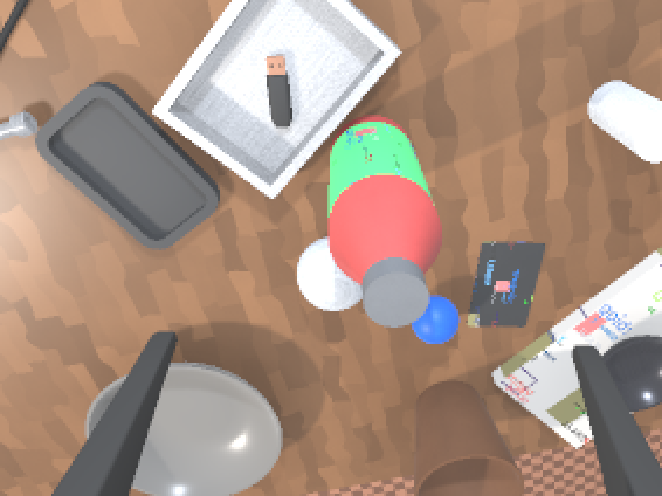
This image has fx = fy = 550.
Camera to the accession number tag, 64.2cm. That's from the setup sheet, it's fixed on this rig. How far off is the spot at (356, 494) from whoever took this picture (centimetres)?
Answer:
181.3
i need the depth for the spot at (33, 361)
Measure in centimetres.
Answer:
50.7
